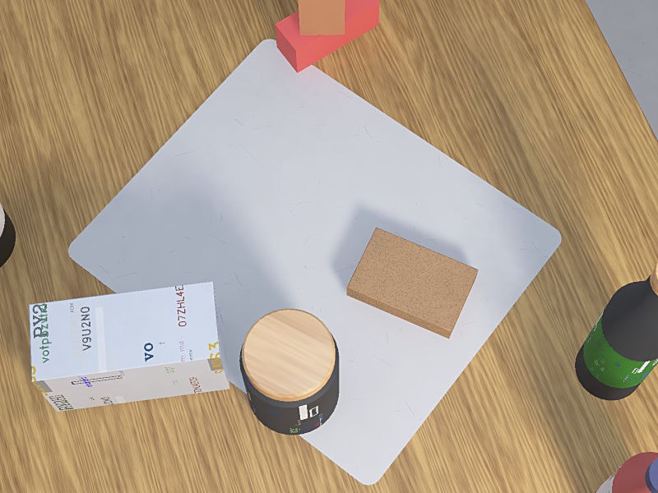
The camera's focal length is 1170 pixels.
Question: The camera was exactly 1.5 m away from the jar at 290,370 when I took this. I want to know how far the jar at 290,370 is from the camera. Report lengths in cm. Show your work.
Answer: Distance ≈ 150.0 cm (from the question)
No estimate is needed, so the answer is 150.0 cm.
